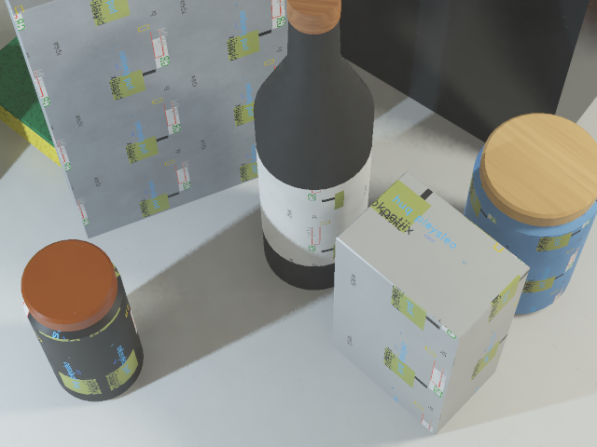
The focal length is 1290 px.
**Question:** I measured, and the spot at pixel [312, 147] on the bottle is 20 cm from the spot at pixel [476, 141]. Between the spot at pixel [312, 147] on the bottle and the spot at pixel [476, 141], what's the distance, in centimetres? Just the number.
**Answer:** 20

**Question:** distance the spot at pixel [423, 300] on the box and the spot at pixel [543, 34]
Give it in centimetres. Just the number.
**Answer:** 16.6

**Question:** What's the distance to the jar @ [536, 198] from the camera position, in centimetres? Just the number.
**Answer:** 61.9

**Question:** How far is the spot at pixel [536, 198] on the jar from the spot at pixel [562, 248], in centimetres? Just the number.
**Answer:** 3.7

